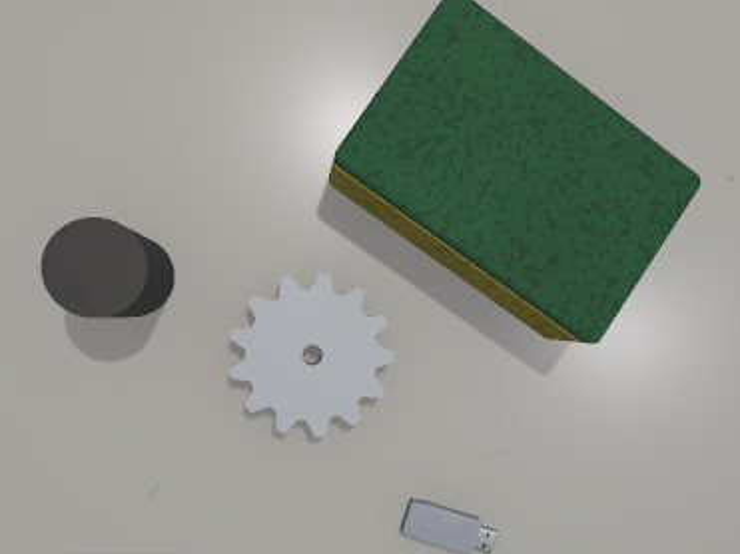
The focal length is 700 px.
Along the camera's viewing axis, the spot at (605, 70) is 9.6 in out.
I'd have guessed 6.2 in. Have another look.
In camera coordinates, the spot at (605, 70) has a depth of 9.6 in.
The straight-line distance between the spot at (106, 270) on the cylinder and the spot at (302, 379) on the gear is 2.6 in.
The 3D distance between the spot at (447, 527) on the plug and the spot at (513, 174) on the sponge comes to 4.5 in.
